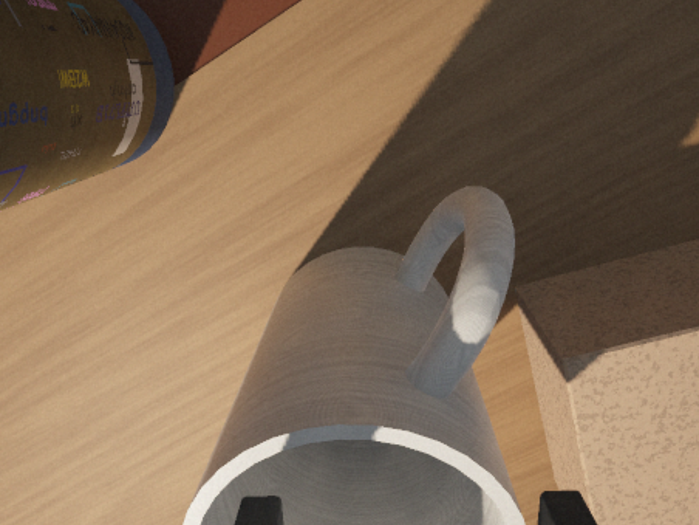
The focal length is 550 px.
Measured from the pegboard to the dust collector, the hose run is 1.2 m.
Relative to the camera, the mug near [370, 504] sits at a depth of 0.158 m.
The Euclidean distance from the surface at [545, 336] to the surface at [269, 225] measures 0.094 m.
